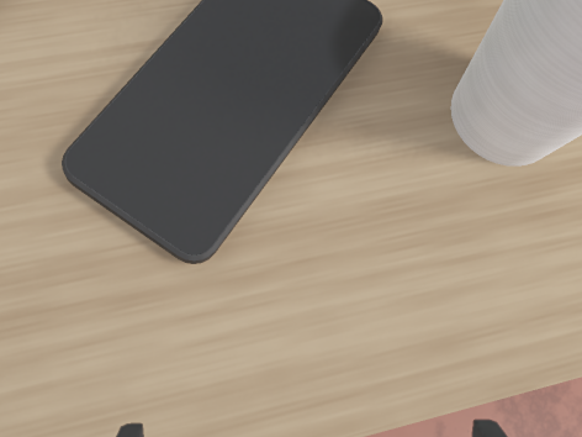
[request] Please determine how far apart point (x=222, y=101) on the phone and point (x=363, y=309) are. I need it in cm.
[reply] Approx. 10.7 centimetres
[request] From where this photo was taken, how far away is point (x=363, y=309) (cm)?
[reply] Approx. 26.9 centimetres
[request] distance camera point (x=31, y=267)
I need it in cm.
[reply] Approx. 25.2 centimetres
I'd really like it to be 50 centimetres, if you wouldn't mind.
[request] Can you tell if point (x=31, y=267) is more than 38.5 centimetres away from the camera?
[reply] No
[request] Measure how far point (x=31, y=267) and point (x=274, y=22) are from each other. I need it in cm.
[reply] Approx. 15.3 centimetres
